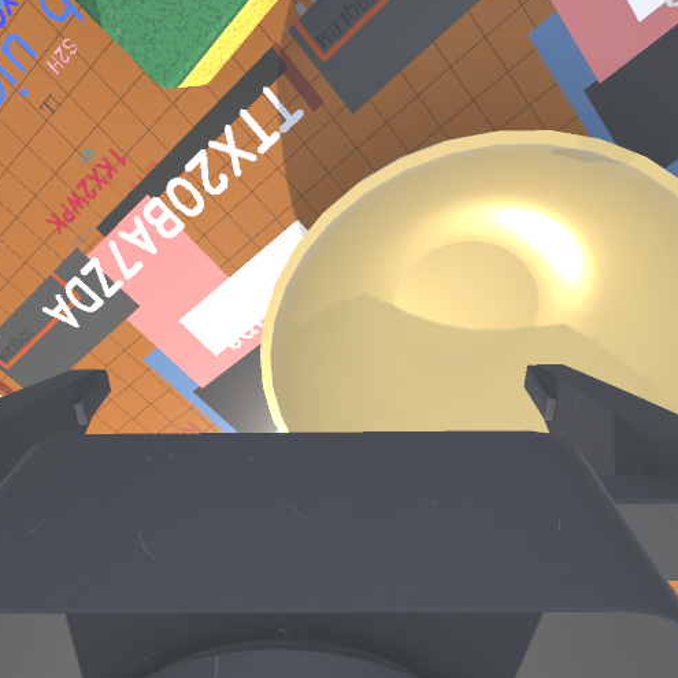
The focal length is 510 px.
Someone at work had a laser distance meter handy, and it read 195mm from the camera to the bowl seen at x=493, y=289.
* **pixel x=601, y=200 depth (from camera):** 158mm.
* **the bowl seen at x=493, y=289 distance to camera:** 195mm.
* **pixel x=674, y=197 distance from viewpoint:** 132mm.
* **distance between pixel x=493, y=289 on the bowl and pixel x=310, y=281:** 72mm.
